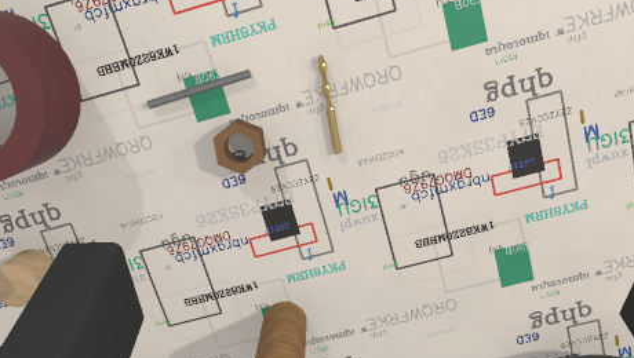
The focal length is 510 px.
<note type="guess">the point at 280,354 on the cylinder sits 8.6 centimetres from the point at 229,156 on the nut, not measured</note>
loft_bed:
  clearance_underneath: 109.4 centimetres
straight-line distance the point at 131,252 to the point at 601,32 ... 36.7 centimetres
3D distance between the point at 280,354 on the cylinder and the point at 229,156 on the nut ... 13.6 centimetres
